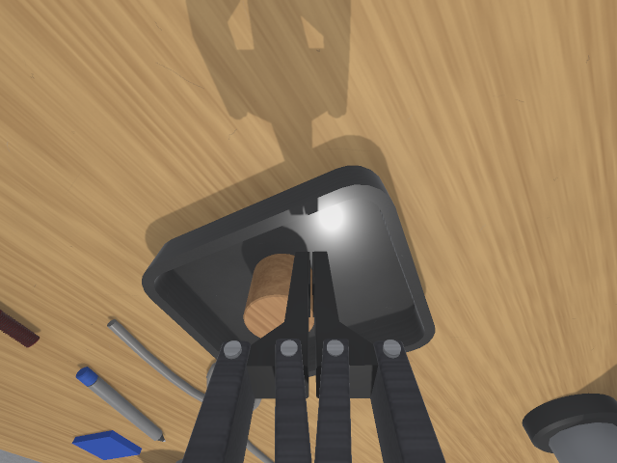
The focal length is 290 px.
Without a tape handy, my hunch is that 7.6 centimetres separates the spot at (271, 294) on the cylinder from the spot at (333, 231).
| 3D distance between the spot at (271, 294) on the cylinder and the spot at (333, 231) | 5.1 centimetres |
